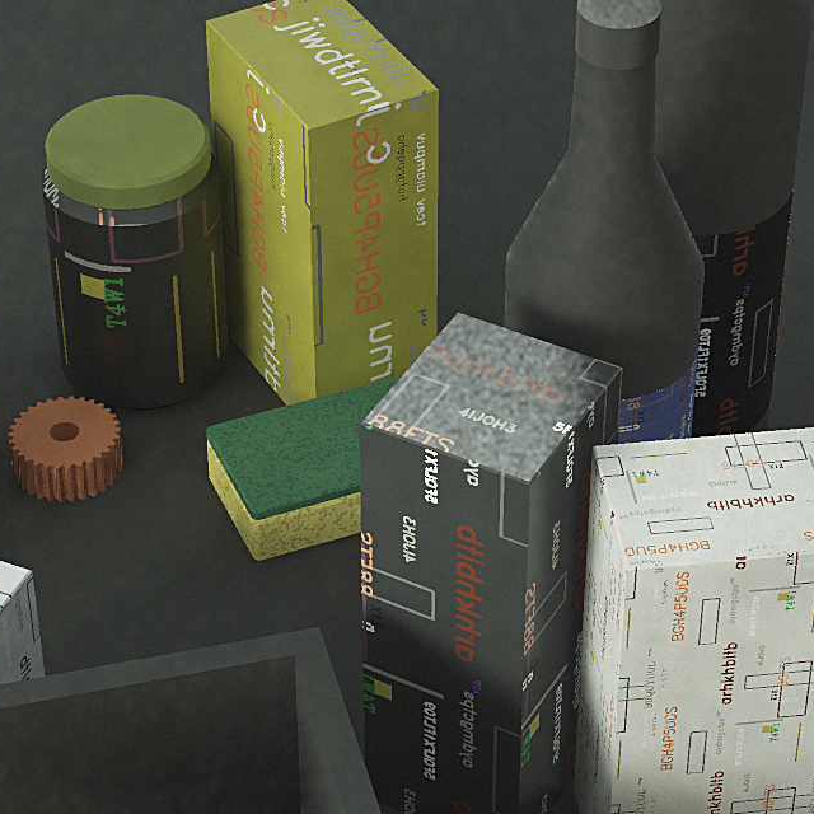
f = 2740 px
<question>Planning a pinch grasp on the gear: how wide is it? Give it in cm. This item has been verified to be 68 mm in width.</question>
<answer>6.8</answer>
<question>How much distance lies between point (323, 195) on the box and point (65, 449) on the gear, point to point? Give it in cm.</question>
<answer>23</answer>
